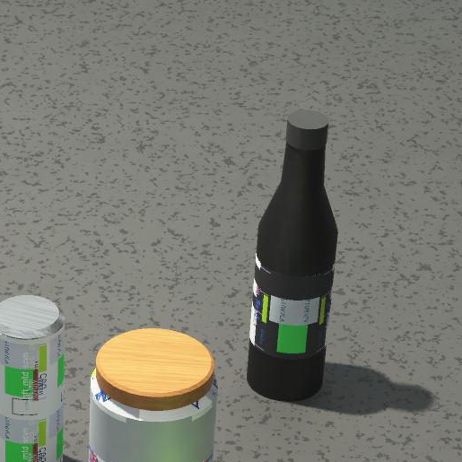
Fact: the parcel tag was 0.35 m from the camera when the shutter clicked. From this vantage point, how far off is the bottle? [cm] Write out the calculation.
True size ~ 5.9 cm
Endpoints: (256, 251), (335, 259)
Apparent size = sqrt((335 - 256)**2 + (259 - 251)**2) = 79 px
Focal length ~ 2040 px
Depth = focal length * true size / apparent size = 2040 * 5.9 / 79 = 152.4 cm
